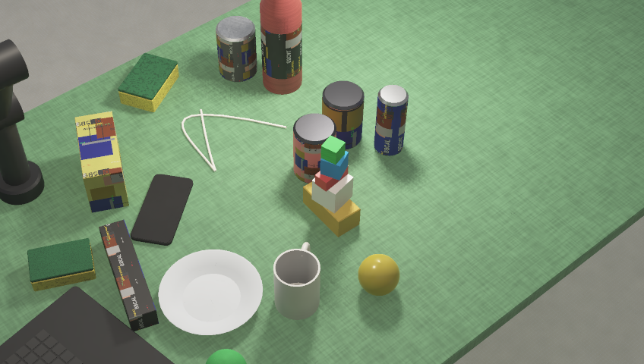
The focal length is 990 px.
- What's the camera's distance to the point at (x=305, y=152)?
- Approximately 1.68m.
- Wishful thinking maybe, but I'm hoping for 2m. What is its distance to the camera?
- Around 1.68m.
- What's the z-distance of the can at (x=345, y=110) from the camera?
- I'd estimate 1.72m.
